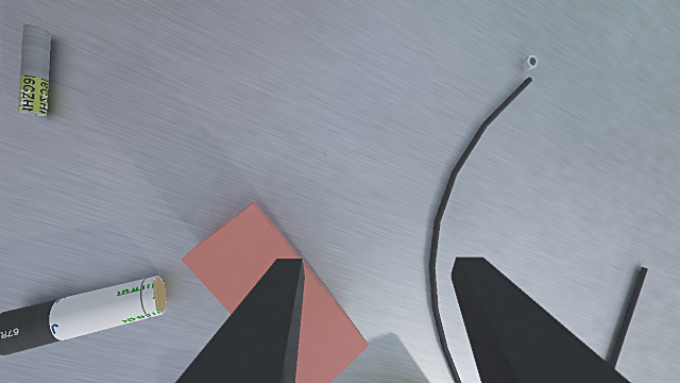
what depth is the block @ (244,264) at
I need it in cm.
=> 14.7
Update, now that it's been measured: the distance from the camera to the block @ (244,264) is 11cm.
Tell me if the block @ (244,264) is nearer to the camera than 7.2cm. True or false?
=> False.
